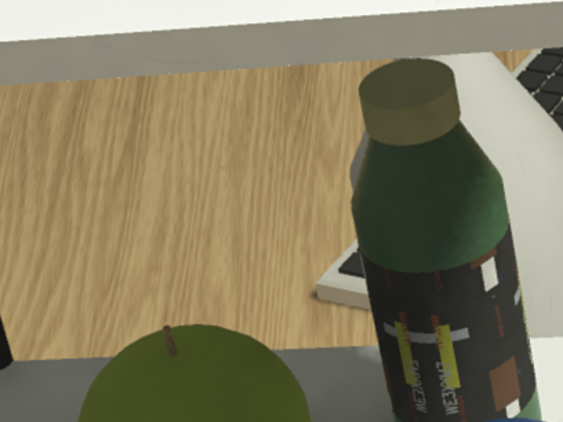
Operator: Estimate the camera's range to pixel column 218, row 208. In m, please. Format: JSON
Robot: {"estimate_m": 1.541}
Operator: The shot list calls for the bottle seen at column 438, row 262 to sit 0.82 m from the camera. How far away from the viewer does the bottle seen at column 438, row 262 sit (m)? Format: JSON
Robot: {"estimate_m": 0.849}
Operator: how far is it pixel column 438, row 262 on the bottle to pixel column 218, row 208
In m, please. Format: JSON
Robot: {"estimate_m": 0.697}
